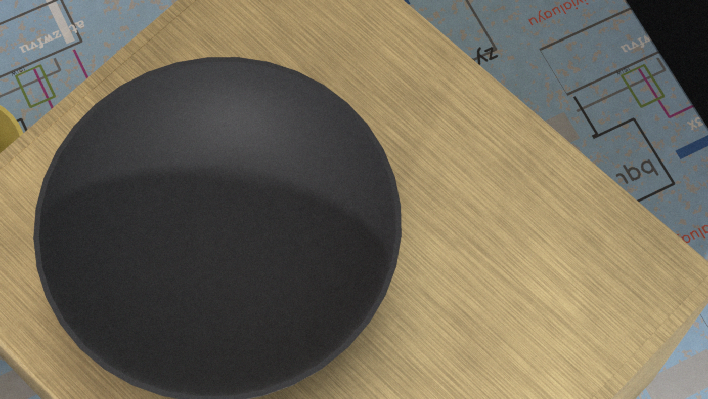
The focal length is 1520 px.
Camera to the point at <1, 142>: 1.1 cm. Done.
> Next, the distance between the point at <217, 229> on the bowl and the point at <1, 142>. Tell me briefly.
The distance is about 0.292m.
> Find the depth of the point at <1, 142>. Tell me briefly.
Roughly 1.103m. The 1.1 cm figure must have the wrong number or unit.
